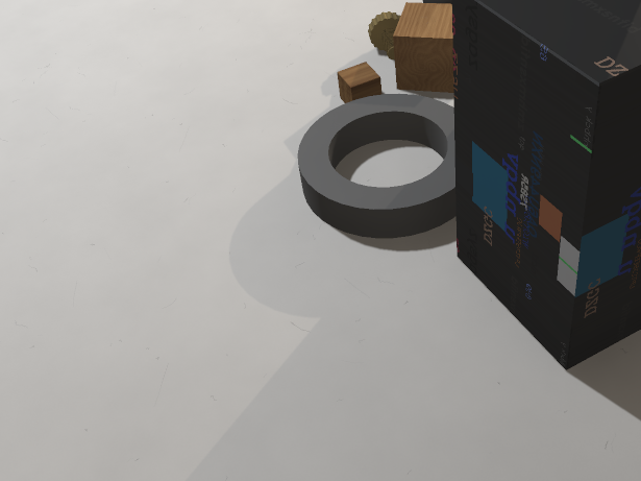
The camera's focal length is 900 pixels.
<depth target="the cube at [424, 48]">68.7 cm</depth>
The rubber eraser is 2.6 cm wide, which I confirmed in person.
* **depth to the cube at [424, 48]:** 68.7 cm
